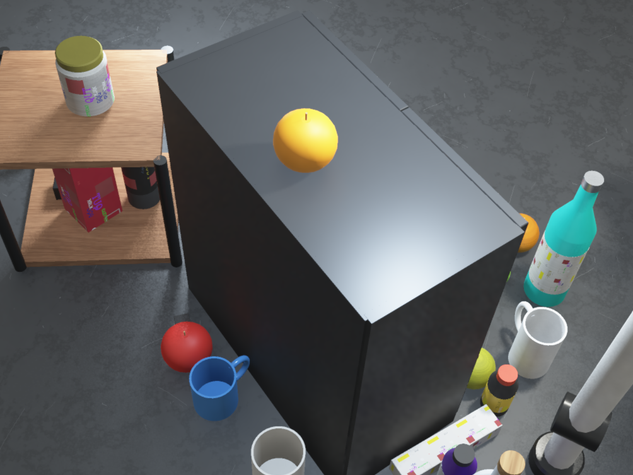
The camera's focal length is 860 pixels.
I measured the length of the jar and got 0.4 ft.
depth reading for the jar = 4.3 ft.
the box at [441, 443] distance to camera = 4.4 ft.
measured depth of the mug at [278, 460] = 4.4 ft.
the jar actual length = 0.4 ft.
